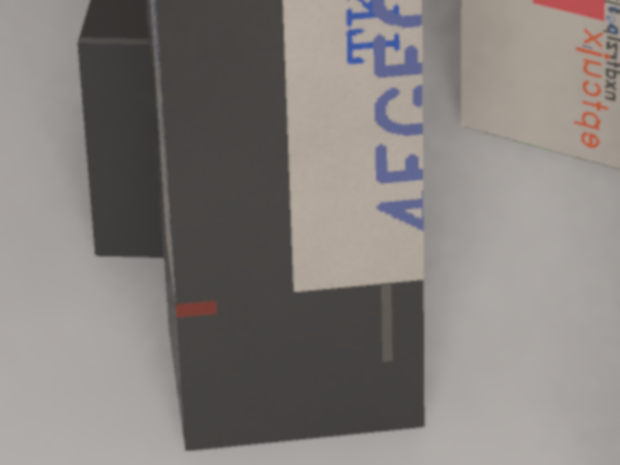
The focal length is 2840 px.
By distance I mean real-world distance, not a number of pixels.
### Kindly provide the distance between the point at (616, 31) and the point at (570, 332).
About 2.7 inches.

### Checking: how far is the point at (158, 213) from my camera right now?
22.6 inches, roughly.

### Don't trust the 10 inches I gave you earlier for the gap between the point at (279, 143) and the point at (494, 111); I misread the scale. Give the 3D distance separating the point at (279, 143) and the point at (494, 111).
They're about 5 inches apart.

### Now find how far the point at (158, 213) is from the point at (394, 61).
approx 4 inches

